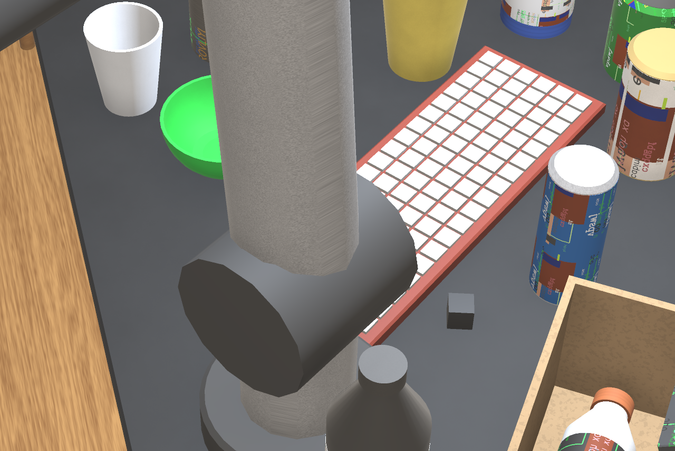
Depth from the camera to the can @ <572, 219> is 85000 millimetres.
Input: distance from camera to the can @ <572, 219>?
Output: I think there's been a mix-up: it looks like 1157 millimetres, not 85000 millimetres.
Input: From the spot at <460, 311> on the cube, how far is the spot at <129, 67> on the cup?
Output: 361 millimetres
